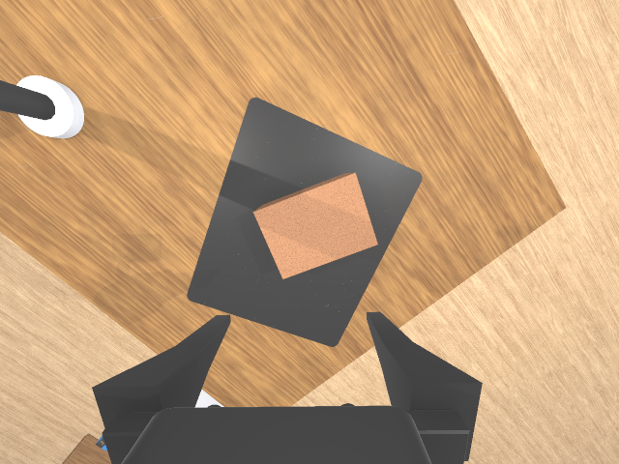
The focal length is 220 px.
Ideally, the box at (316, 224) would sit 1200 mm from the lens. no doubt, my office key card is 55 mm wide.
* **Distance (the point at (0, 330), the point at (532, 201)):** 2290 mm
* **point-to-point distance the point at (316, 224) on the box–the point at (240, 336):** 335 mm
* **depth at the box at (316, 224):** 349 mm
